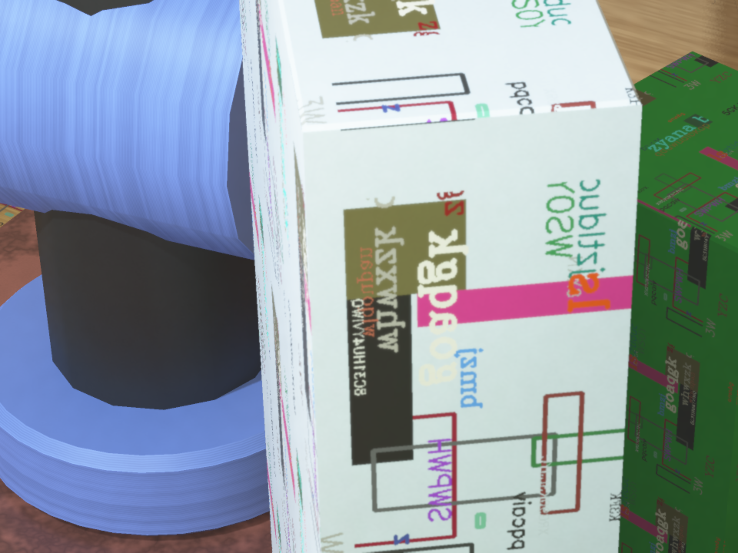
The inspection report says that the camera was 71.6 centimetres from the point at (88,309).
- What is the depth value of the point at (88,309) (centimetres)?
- 71.6 centimetres
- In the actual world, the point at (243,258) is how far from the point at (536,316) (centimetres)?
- about 31.7 centimetres
